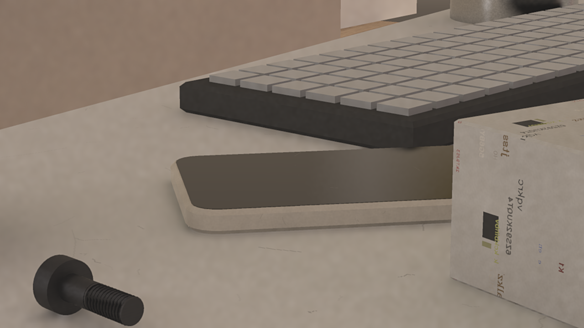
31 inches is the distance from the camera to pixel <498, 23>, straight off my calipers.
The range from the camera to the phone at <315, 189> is 18.5 inches.
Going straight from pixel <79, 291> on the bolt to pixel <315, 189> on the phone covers 4.9 inches.
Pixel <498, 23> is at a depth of 31 inches.
